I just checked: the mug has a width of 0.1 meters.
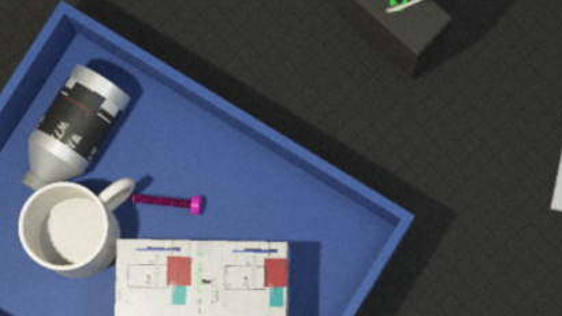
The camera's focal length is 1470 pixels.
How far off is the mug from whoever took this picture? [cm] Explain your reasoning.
Real size ≈ 10.0 cm (your figure)
Edges: (19, 233), (117, 226)
Size in pixels = √((117 − 19)² + (233 − 226)²) = 98 px
Depth = focal length × real size / size in pixels = 1470 × 10.0 / 98 = 150.0 cm
